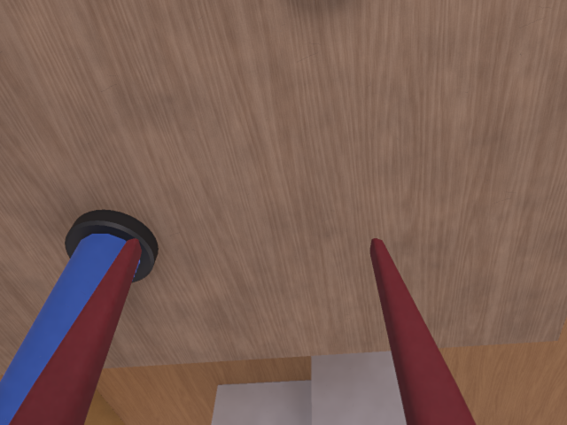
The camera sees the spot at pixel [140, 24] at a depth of 325 millimeters.
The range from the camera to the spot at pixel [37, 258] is 487 millimeters.
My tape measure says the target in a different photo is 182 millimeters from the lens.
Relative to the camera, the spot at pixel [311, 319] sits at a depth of 535 millimeters.
